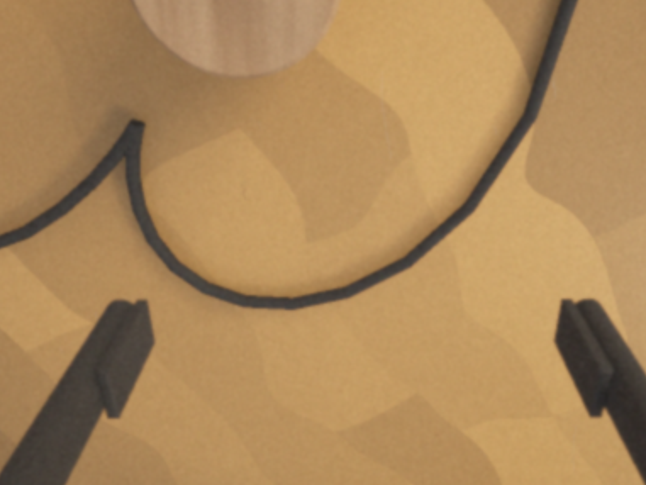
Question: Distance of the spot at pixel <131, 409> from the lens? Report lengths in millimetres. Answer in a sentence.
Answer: The camera is 266 mm from the spot at pixel <131, 409>.

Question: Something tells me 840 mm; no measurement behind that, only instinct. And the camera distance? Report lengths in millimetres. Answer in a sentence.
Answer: I'd estimate 266 mm.

